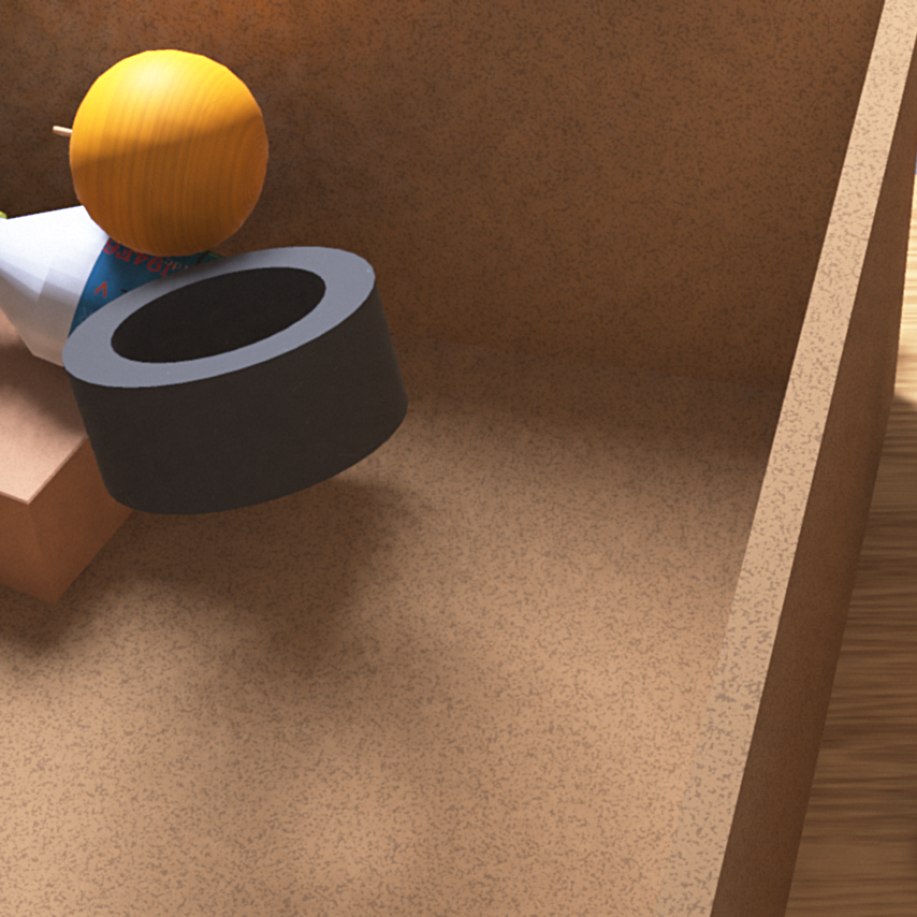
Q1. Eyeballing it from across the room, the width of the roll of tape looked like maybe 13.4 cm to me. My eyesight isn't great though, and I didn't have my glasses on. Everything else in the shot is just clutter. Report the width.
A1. Approximately 10.7 cm.

